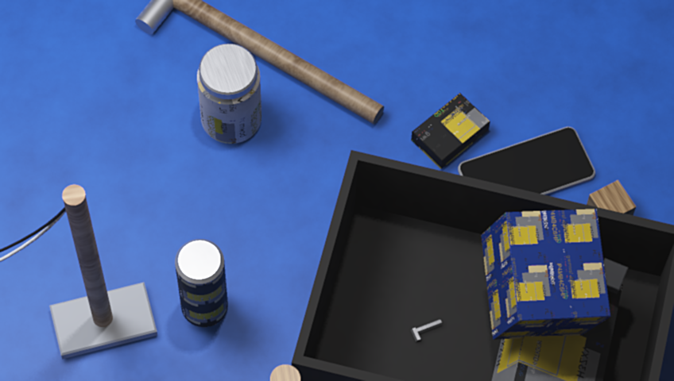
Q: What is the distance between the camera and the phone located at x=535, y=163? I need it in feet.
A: Depth: 7.8 feet.
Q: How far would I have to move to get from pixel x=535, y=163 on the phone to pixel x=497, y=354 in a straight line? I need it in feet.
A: approx 0.8 feet
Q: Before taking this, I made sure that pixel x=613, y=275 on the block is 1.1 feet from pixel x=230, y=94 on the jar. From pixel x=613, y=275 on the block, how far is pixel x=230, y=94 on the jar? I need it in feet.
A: I get 1.1 feet.
